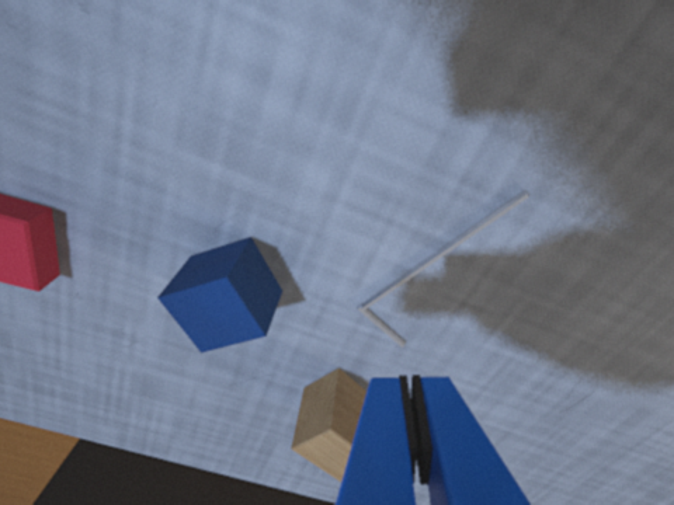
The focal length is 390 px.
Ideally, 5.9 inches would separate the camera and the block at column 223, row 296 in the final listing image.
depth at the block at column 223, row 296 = 5.6 inches
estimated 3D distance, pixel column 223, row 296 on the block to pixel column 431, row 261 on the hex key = 3.2 inches
